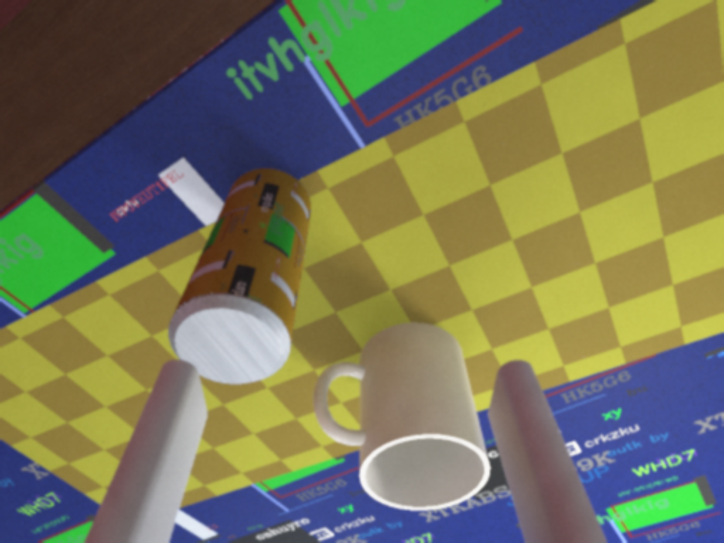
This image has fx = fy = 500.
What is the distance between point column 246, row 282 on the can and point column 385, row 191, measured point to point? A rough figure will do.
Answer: 14 cm
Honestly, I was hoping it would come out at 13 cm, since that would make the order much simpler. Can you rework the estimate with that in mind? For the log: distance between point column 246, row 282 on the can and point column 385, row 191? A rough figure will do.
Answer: 14 cm
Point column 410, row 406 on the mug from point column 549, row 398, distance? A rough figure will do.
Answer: 18 cm
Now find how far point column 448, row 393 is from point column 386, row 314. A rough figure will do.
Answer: 8 cm
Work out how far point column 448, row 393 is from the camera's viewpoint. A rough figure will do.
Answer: 33 cm
